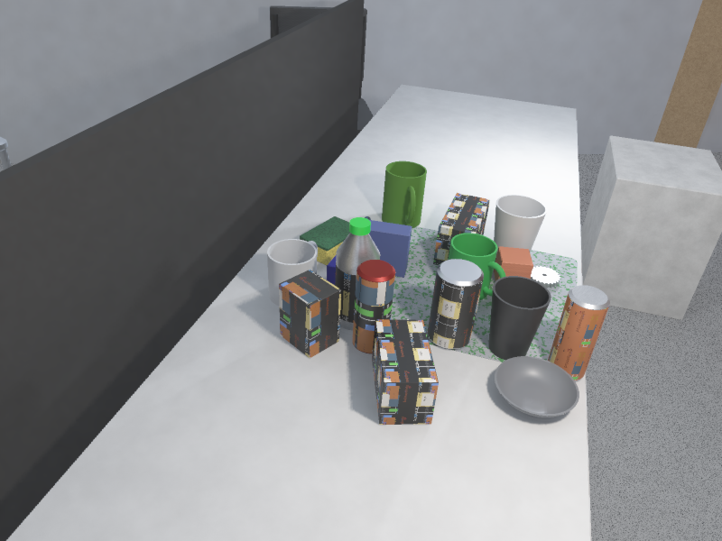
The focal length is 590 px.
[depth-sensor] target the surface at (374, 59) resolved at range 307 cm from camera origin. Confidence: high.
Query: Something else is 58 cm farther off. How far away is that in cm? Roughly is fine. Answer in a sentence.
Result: That would be 365 cm.
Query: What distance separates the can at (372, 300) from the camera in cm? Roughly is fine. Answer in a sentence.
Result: The depth is 80 cm.
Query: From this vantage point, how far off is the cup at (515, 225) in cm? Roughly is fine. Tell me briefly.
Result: Depth: 102 cm.
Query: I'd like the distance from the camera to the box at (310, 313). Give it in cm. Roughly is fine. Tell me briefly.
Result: Depth: 80 cm.
